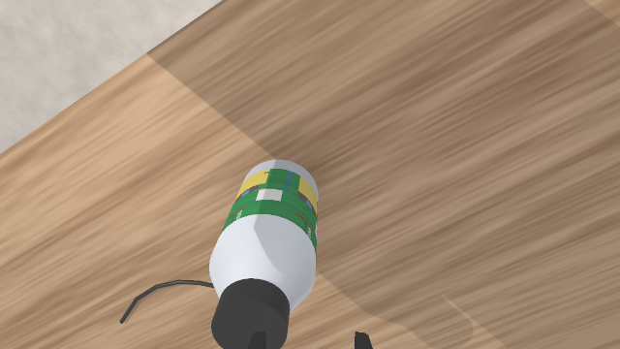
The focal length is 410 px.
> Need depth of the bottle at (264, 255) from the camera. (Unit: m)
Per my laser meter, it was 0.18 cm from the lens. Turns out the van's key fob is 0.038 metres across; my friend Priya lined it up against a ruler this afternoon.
It looks closer to 0.176 metres, so I'd double-check that 0.18 cm.
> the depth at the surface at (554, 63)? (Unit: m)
Looks like 0.231 metres.
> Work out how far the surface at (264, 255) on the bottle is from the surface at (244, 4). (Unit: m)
~0.137 metres
